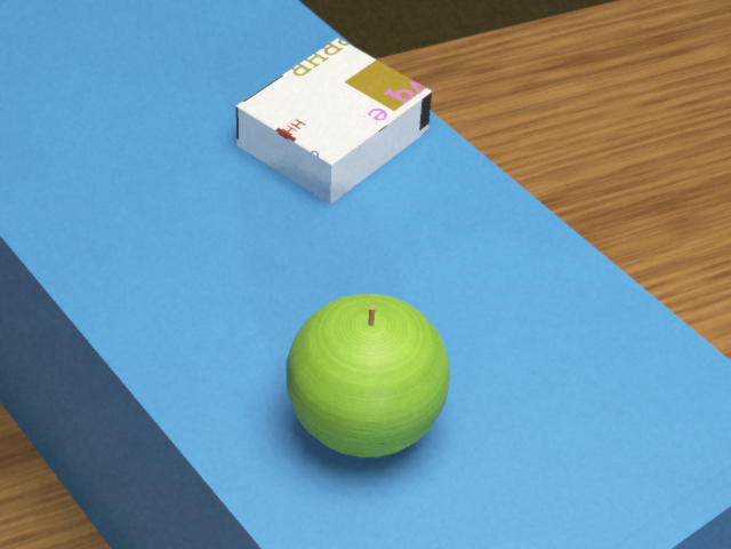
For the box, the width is 88 mm.
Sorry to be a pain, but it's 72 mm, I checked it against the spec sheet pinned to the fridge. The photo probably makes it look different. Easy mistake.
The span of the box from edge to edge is 72 mm.
